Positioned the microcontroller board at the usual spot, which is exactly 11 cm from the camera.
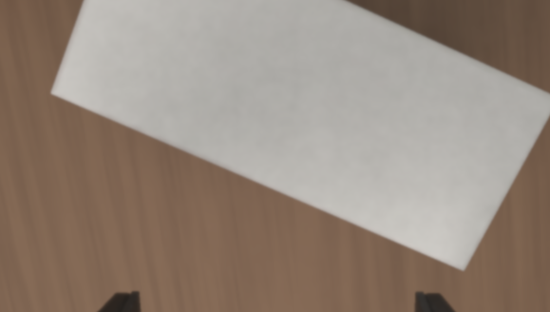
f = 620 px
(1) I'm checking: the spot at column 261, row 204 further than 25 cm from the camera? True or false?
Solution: false
